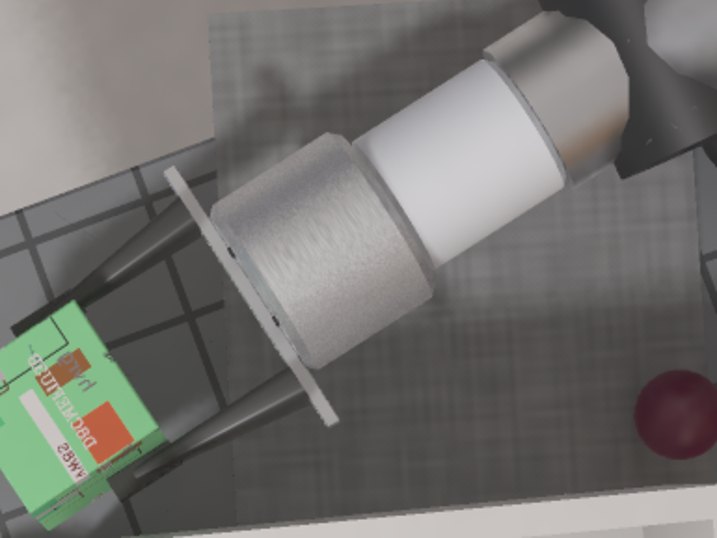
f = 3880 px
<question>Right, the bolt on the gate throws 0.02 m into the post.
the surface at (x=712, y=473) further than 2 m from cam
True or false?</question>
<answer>false</answer>
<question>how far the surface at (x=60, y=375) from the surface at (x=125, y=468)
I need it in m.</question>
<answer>0.05</answer>
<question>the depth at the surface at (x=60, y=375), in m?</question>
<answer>1.57</answer>
